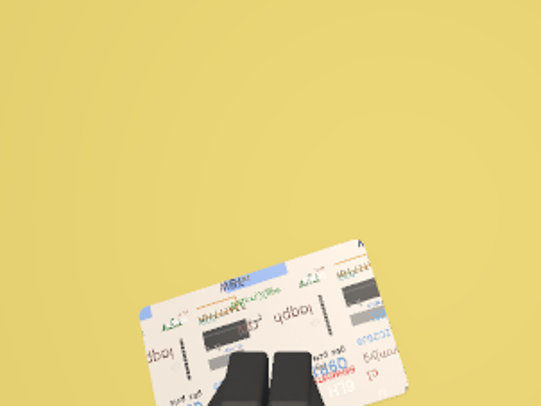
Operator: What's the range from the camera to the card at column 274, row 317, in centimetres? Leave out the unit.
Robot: 22.3
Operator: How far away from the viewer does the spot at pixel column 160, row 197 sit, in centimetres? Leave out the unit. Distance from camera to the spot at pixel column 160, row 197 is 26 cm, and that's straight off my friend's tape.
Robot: 26
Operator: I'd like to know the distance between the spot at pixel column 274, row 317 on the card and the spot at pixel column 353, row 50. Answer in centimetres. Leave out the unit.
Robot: 11.2
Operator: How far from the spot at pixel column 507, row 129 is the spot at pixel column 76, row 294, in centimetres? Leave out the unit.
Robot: 18.1
